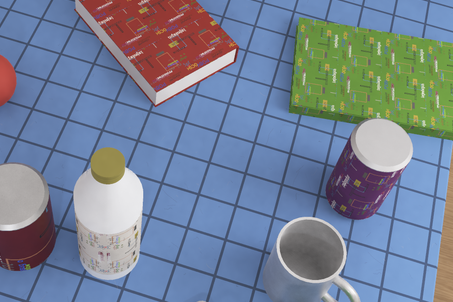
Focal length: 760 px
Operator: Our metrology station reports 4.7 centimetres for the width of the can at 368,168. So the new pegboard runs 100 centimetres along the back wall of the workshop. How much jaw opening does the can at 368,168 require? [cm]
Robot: 4.7 centimetres.
